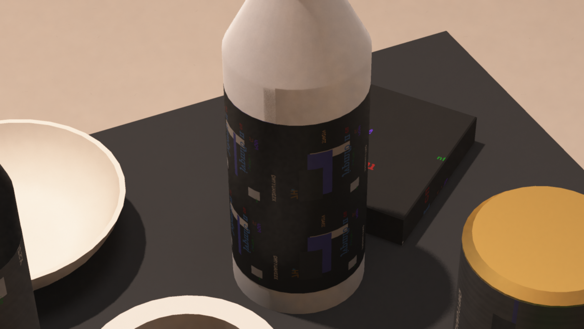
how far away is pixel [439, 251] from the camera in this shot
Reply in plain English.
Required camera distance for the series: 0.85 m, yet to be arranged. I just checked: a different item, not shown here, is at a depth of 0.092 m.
It's 0.735 m away.
